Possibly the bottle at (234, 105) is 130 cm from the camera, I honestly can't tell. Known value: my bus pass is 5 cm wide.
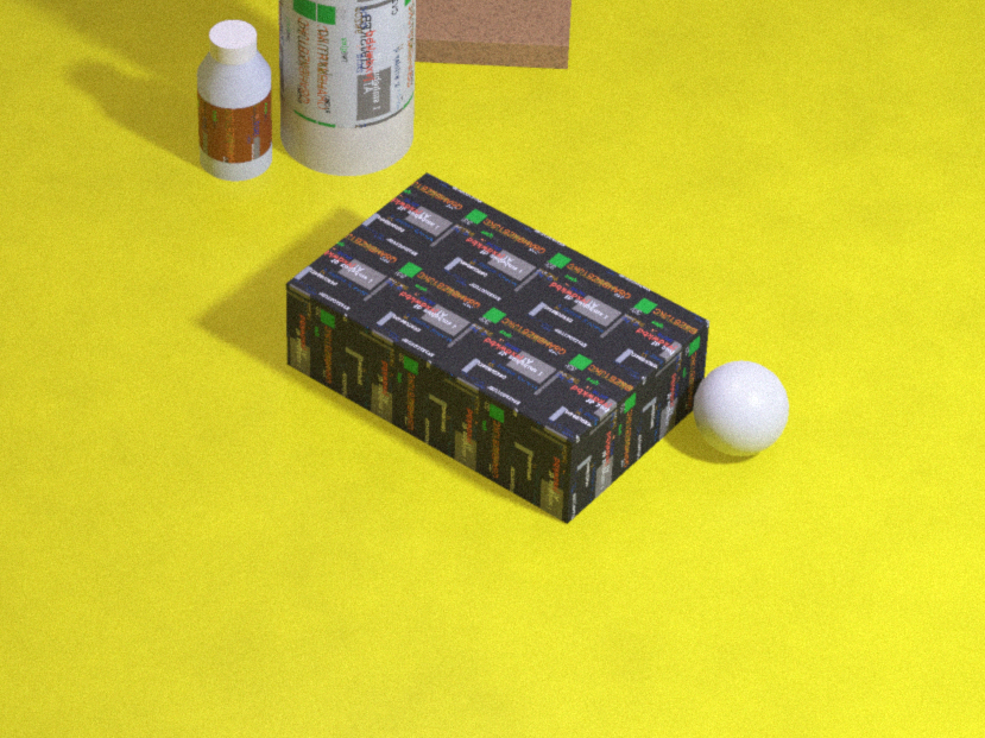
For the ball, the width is 6 cm.
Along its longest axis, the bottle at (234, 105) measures 11 cm.
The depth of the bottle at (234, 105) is 239 cm.
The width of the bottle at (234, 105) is 5 cm.
